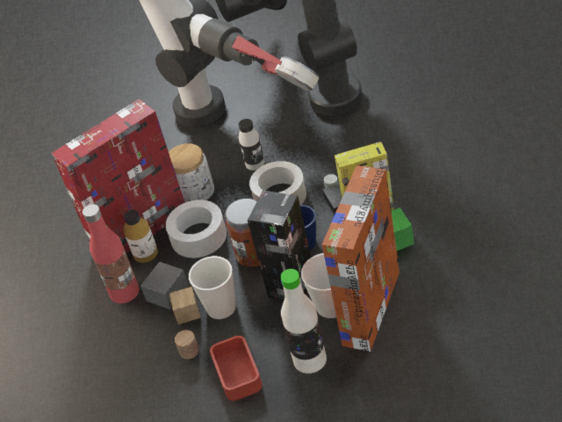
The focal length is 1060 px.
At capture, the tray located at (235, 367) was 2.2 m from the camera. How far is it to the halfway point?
1.1 m
